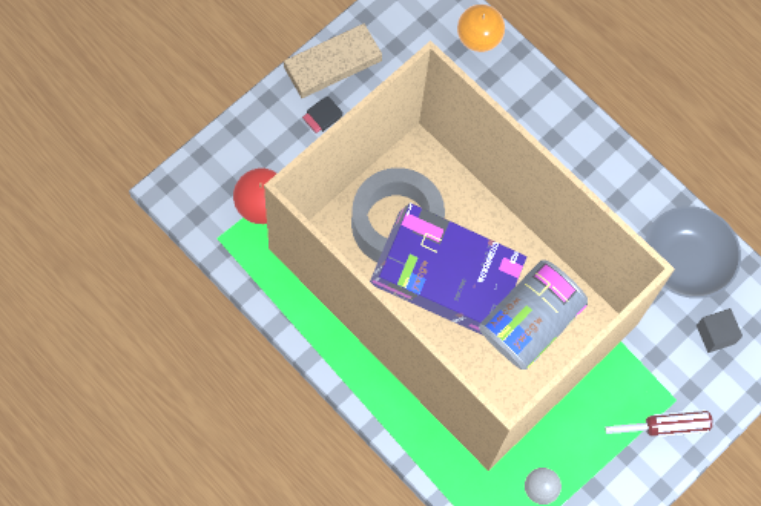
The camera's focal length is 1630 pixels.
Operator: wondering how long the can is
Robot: 0.11 m
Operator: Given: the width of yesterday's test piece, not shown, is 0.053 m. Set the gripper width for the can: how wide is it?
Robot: 0.07 m
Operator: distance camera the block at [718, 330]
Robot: 1.96 m
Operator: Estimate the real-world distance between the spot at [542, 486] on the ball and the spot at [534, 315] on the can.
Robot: 0.21 m
